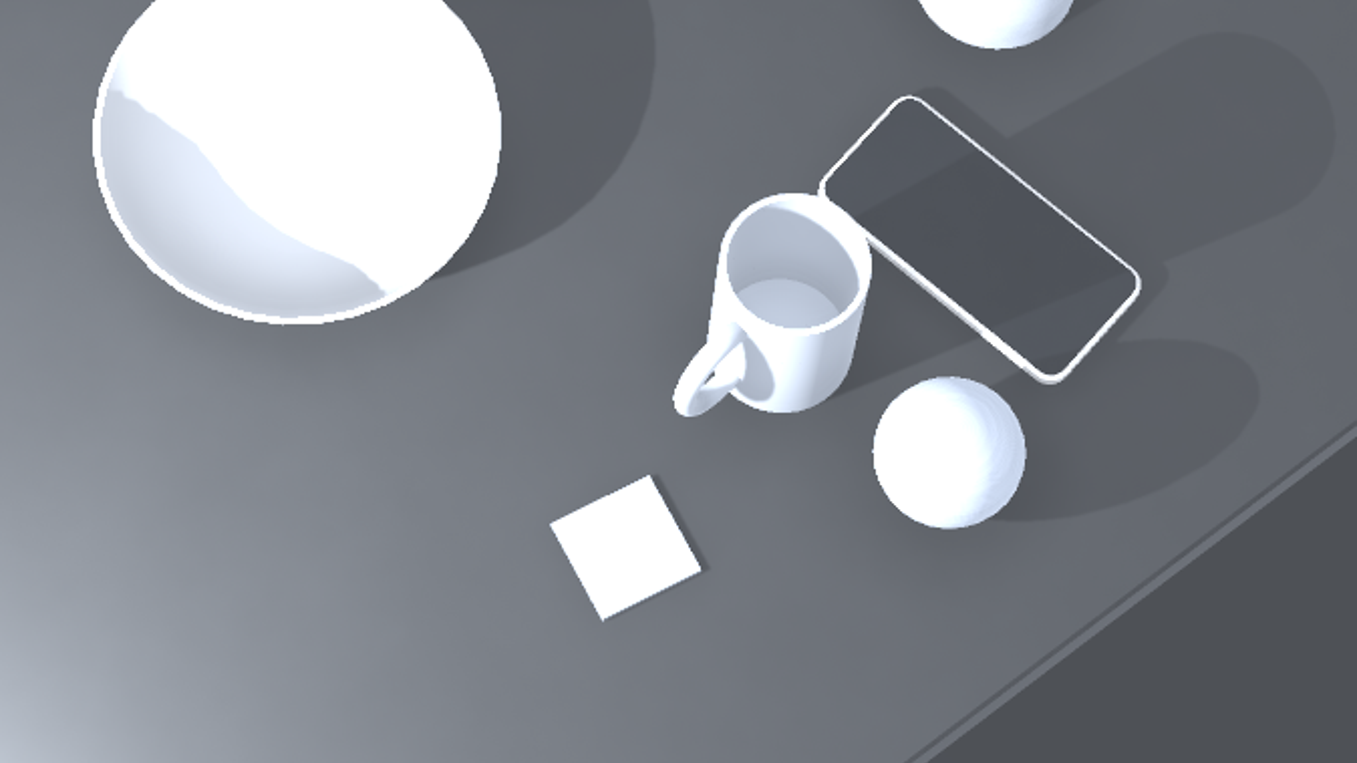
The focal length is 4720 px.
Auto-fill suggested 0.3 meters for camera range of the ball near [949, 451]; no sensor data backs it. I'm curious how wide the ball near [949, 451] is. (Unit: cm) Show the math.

Depth ~ 206.4 cm
Edges: (878, 476), (1019, 429)
Size in the image = sqrt((1019 - 878)**2 + (476 - 429)**2) = 149 px
Real size = depth * size in the image / focal length = 206.4 * 149 / 4720 = 6.5 cm
